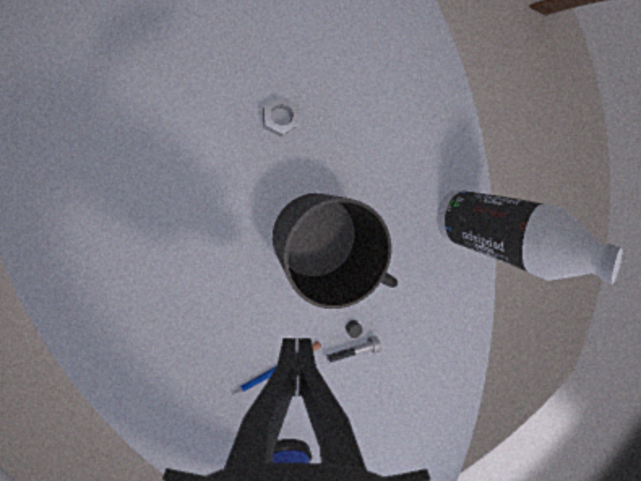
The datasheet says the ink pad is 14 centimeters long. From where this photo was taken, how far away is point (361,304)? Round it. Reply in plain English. Maybe 32 centimeters.
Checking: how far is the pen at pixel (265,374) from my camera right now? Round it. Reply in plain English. The camera is 29 centimeters from the pen at pixel (265,374).
